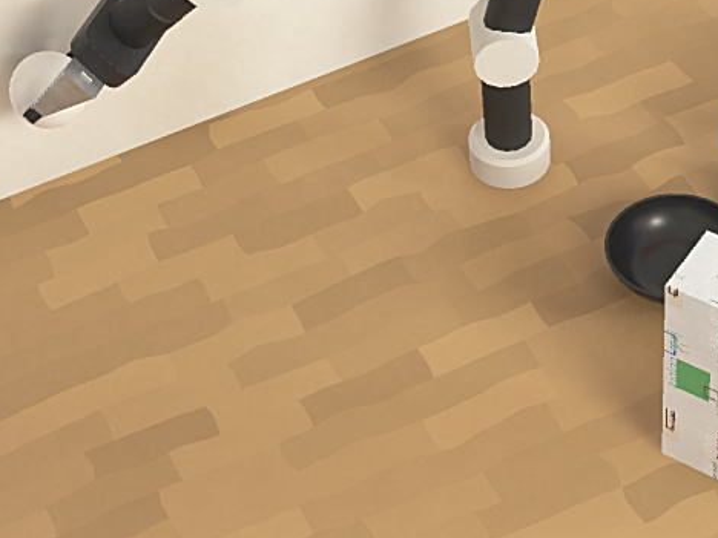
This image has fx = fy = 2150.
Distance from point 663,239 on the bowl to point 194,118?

1.5 ft

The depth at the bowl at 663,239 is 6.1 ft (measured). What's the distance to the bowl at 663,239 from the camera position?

6.1 ft

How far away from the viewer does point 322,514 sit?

5.6 ft

